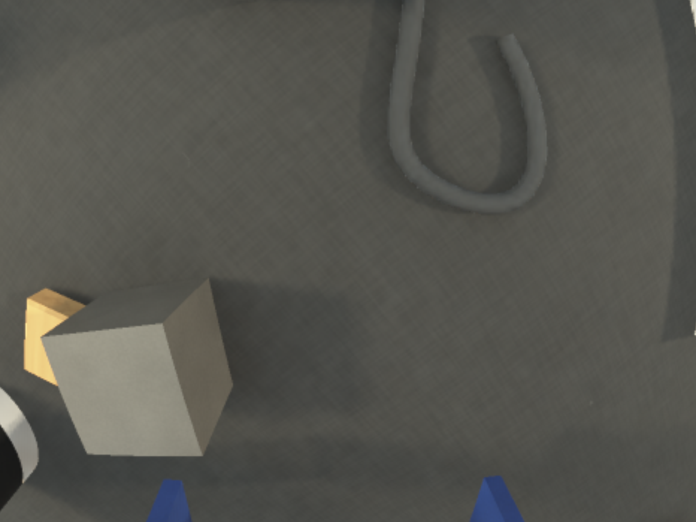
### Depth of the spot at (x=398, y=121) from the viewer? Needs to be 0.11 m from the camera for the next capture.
approximately 0.115 m

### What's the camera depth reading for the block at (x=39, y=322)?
approximately 0.117 m

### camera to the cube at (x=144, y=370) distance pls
approximately 0.095 m

